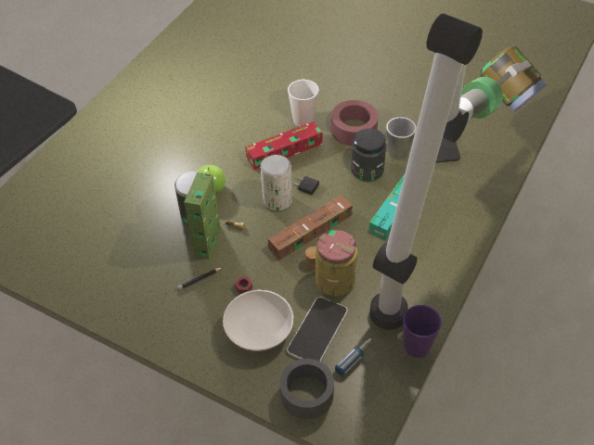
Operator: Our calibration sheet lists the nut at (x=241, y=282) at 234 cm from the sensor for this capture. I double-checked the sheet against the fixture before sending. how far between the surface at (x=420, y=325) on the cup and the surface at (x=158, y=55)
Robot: 151 cm.
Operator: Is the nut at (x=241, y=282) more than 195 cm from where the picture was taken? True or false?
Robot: True.
